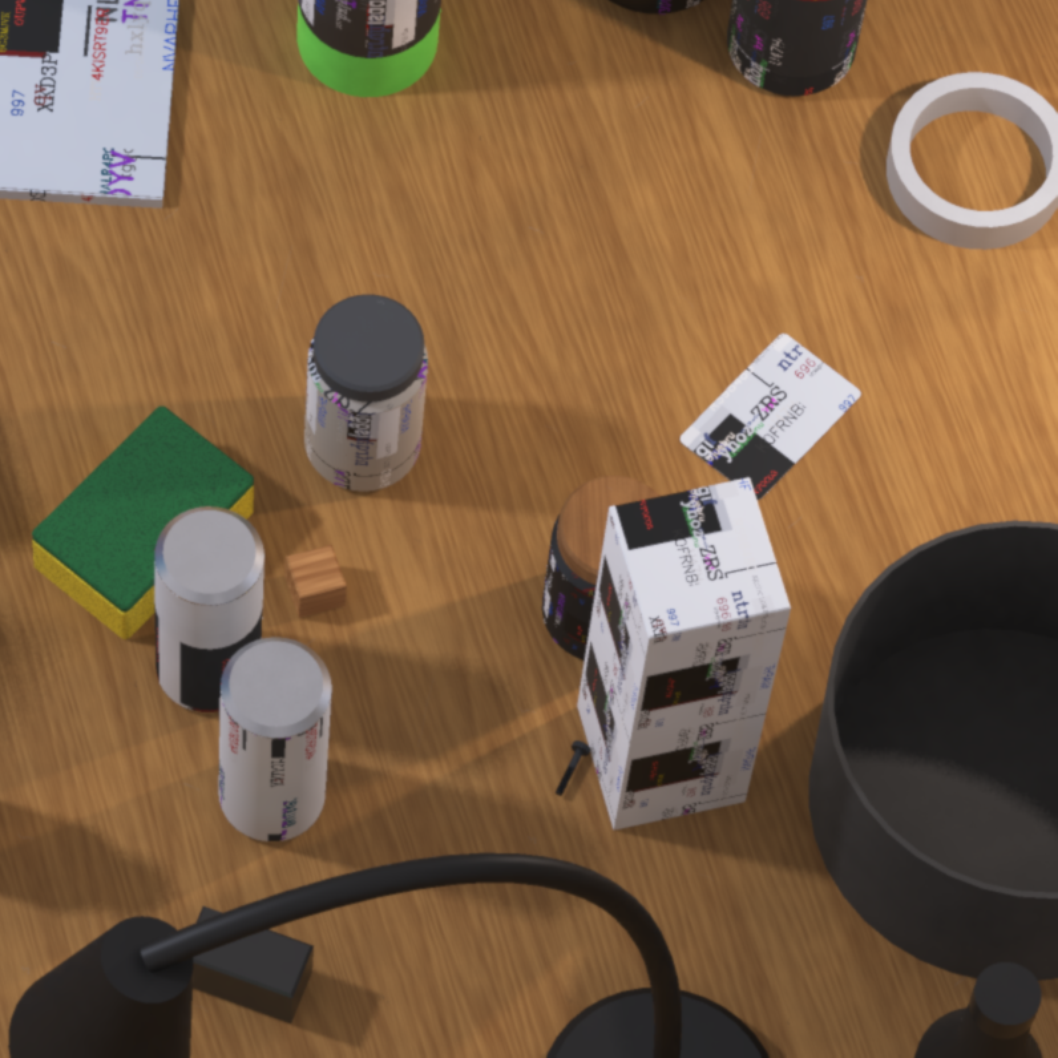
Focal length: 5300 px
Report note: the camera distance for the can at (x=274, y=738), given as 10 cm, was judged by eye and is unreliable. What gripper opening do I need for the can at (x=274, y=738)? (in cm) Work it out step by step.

Depth ~ 255.0 cm
Edges: (220, 737), (328, 741)
Size in pixels = sqrt((328 - 220)**2 + (741 - 737)**2) = 108 px
True size = depth * size in pixels / focal length = 255.0 * 108 / 5300 = 5.2 cm
